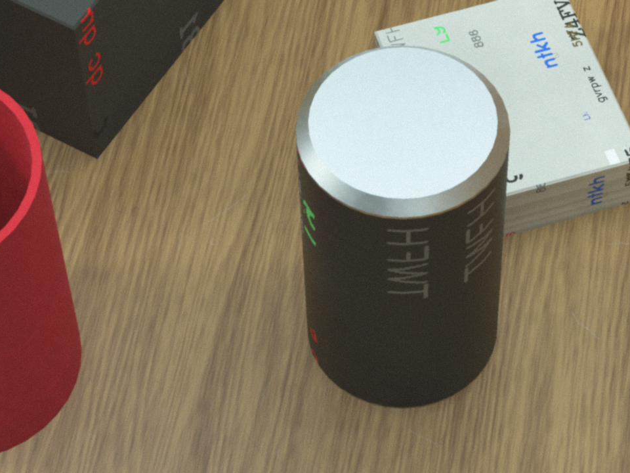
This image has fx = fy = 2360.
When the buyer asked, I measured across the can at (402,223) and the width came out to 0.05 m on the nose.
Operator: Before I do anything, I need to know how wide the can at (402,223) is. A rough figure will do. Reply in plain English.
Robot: I'll go with the given 0.05 m.
